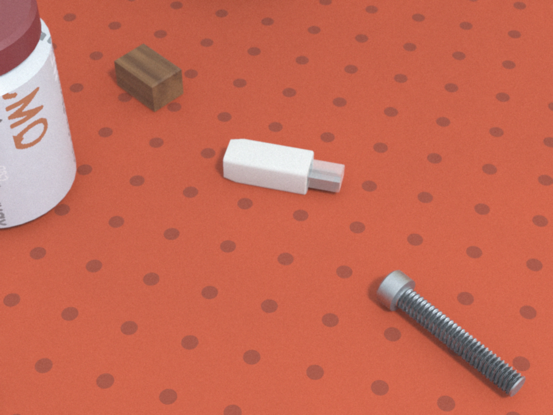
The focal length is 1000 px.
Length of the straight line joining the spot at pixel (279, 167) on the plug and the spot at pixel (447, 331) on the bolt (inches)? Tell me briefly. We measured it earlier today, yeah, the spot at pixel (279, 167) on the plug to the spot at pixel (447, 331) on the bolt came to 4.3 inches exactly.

4.3 inches, going by the figure you gave.

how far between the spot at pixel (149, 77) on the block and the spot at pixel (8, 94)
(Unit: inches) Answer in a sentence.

I get 4.3 inches.

